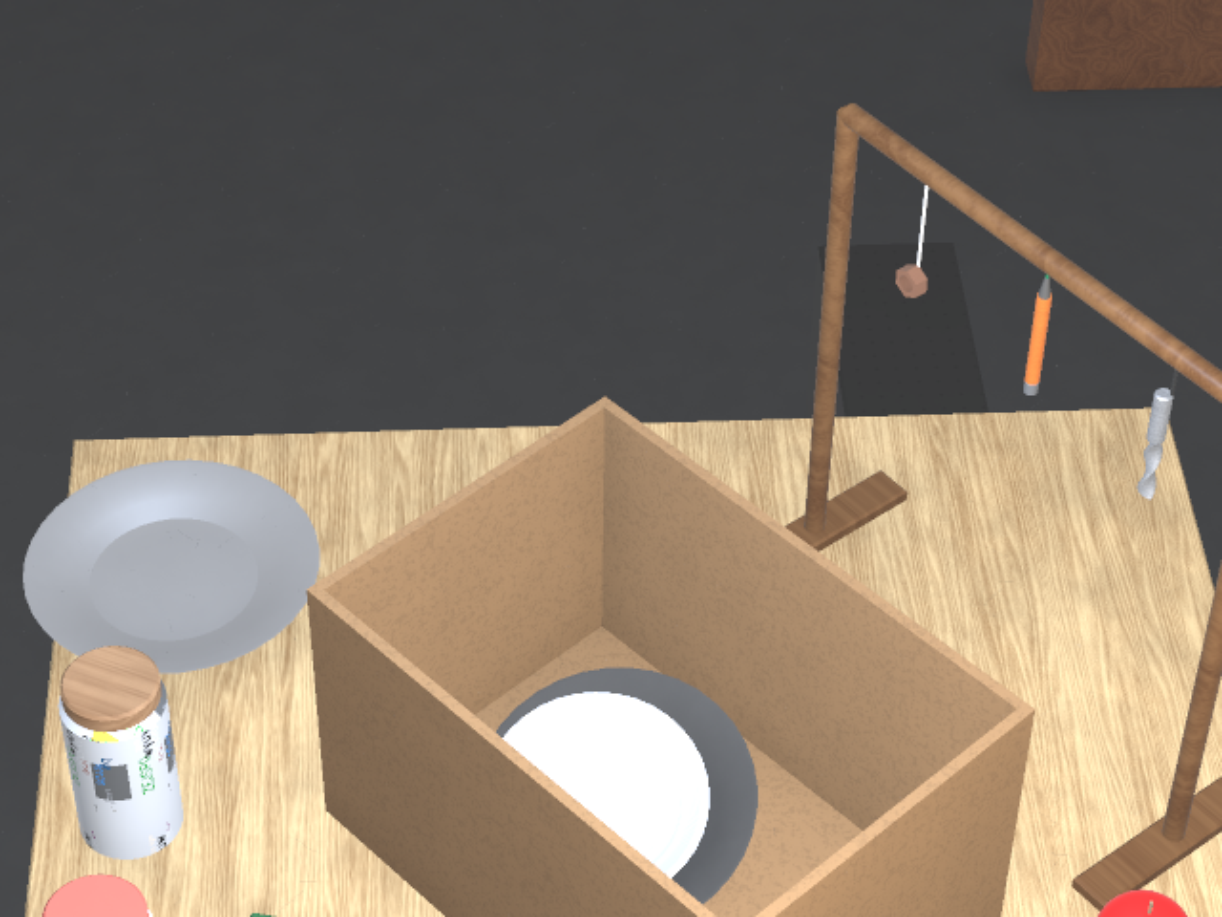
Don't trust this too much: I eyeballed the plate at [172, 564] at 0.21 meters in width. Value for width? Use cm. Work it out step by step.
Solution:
Distance from the camera ≈ 220.0 cm
Edge pixels: (25, 567), (317, 567)
Size in the image = 317 - 25 = 292 px
Focal length ≈ 3030 px
Actual size = distance from the camera * size in the image / focal length = 220.0 * 292 / 3030 = 21.2 cm
